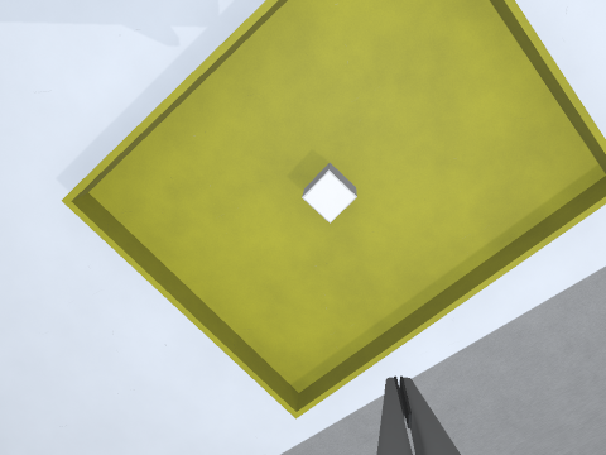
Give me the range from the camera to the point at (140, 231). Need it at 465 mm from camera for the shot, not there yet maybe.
365 mm
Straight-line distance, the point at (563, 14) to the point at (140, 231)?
332 mm
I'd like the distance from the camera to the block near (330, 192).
316 mm
